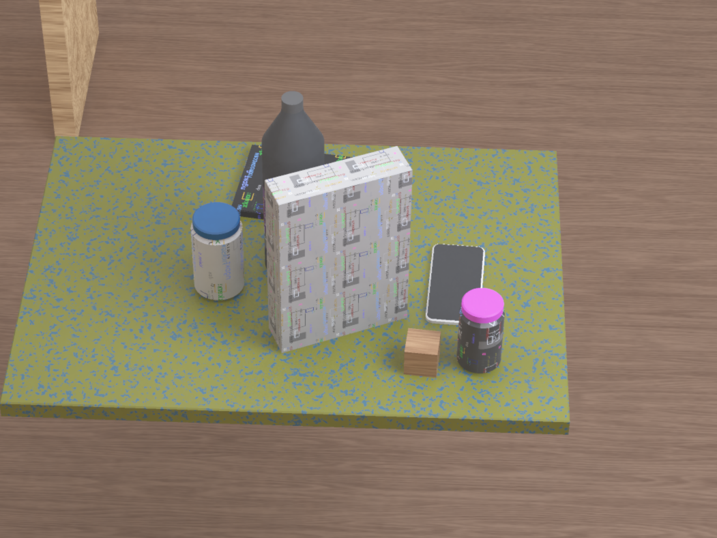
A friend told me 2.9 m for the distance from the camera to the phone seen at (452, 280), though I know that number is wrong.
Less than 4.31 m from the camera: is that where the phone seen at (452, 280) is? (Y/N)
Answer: Y
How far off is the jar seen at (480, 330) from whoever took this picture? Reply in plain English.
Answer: 2.89 m.
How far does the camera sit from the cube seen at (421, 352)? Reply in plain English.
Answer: Somewhere near 2.92 m.
